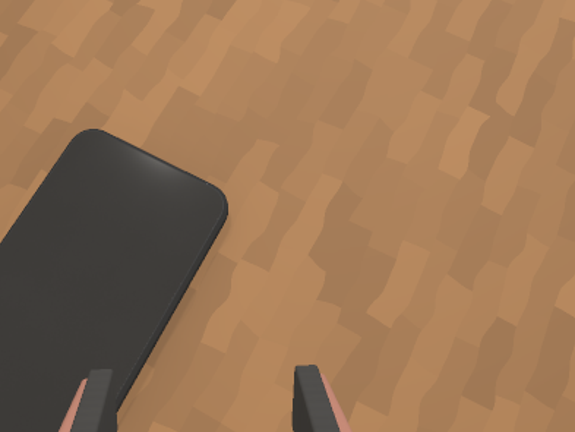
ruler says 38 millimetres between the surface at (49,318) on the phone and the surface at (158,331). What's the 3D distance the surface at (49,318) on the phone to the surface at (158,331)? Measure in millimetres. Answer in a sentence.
The surface at (49,318) on the phone and the surface at (158,331) are 38 millimetres apart.
